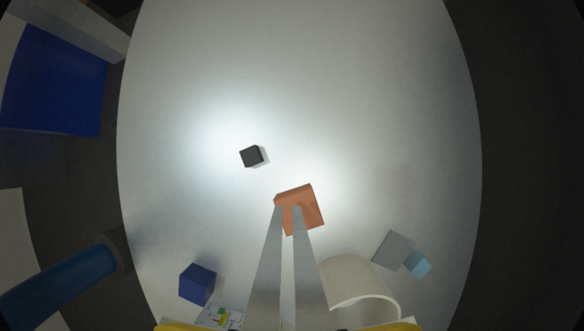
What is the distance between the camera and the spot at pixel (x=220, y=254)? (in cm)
Its depth is about 22.9 cm.
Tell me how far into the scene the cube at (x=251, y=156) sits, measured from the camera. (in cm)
Looks like 20.6 cm.
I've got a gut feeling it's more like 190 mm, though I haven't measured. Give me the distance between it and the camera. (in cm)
I'd estimate 20.6 cm.
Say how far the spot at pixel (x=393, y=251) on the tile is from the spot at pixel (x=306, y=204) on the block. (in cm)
It's about 14.2 cm.
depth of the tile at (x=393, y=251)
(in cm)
The camera is 22 cm from the tile at (x=393, y=251).
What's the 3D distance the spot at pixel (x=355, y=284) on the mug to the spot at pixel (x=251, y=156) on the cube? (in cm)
Around 16.2 cm.
